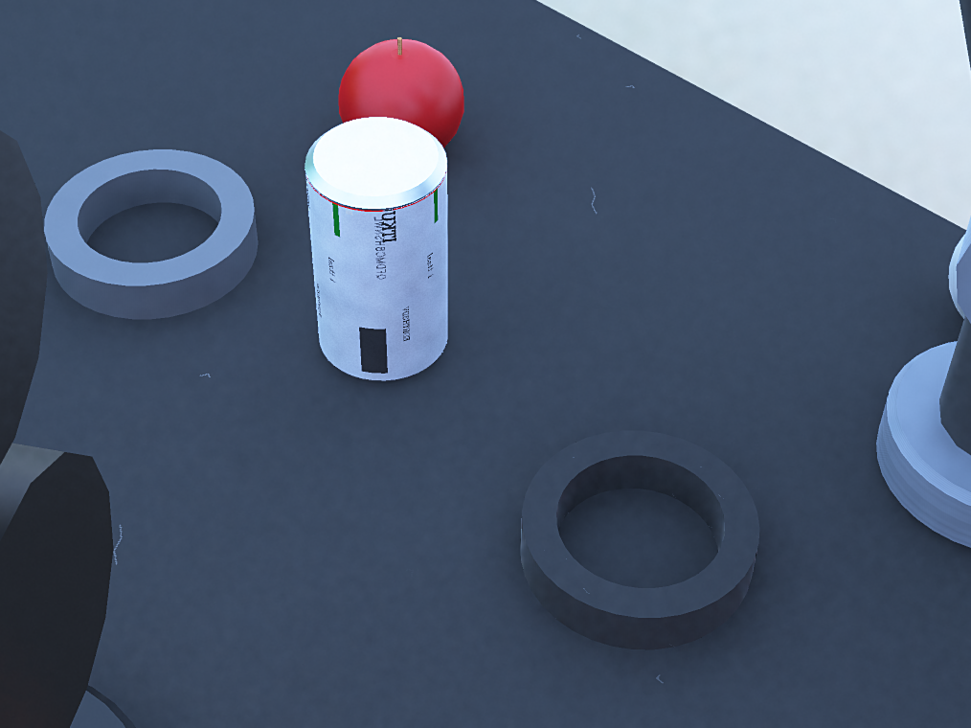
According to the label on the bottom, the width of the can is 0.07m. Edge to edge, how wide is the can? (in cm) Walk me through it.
Actual size = 7.0 cm, as given
So the width is 7.0 cm.
